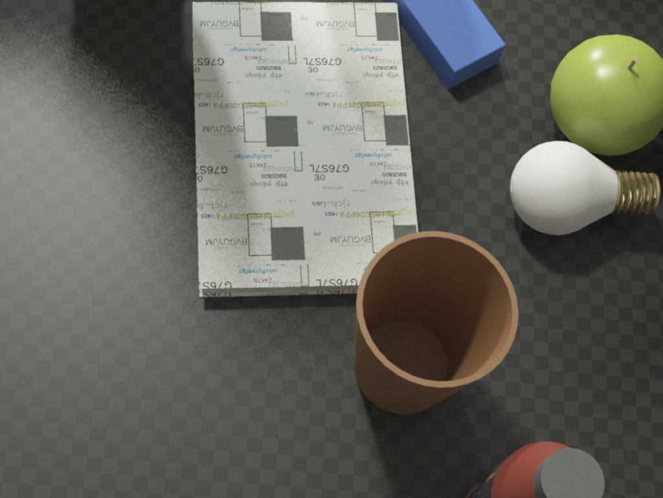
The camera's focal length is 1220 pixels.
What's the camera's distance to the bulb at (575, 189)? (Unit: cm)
roughly 69.6cm

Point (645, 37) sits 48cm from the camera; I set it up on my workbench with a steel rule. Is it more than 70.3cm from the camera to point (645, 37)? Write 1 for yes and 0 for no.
0

